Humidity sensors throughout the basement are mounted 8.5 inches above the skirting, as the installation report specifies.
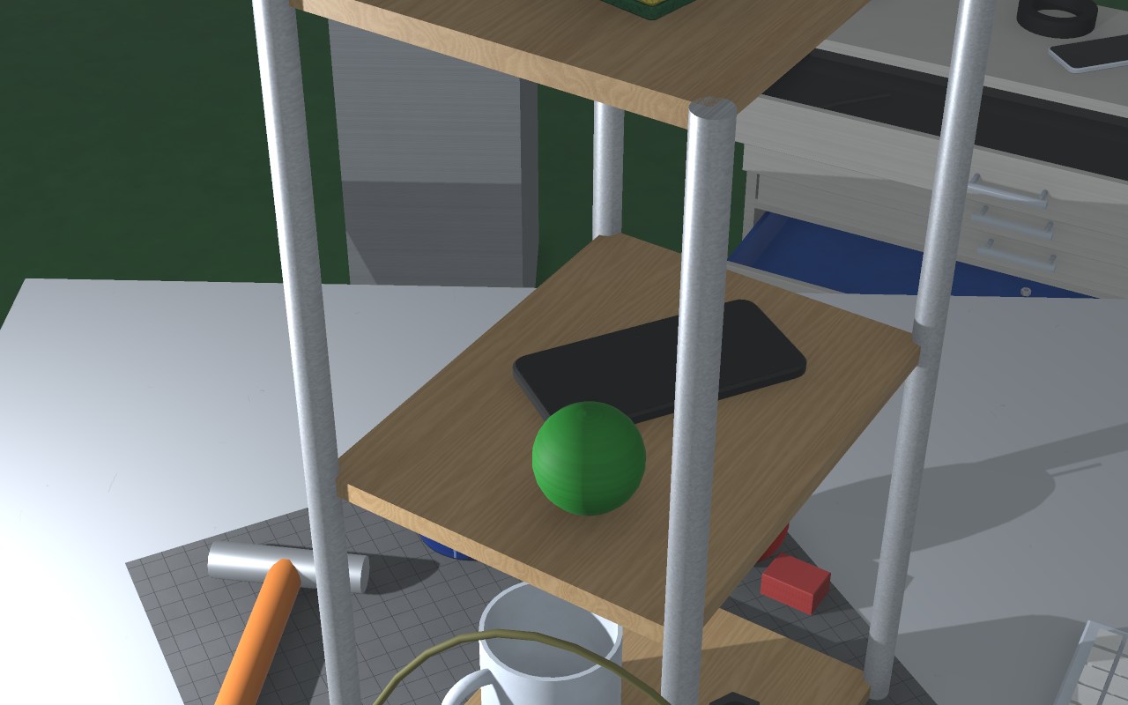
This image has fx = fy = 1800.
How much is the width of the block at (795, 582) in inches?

1.3 inches

